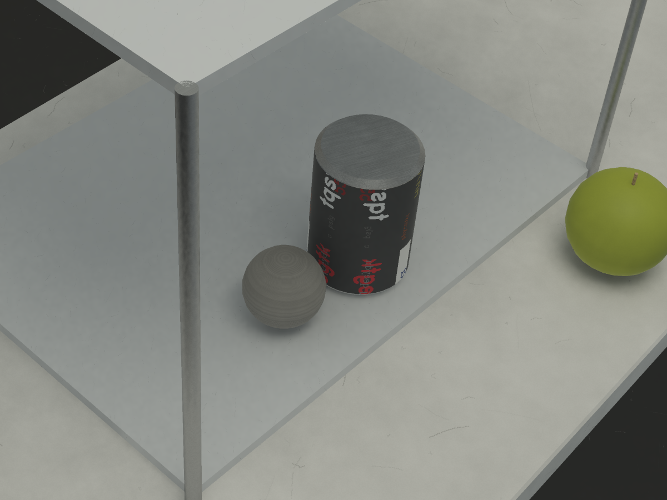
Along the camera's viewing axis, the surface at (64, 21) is 256 cm out.
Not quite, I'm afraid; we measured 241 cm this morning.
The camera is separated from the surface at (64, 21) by 241 cm.
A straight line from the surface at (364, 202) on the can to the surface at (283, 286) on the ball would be 7 cm long.
